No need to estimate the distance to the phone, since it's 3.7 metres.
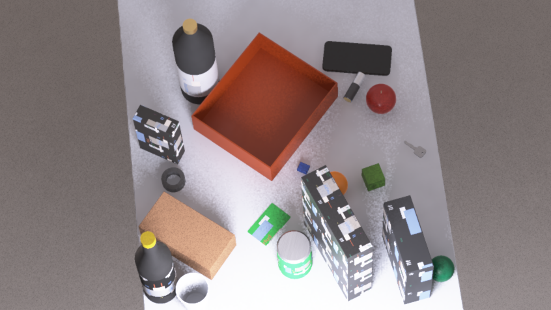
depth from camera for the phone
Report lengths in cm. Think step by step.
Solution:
Depth ~ 370.0 cm (given)
There's nothing to calculate: the depth is 370.0 cm.
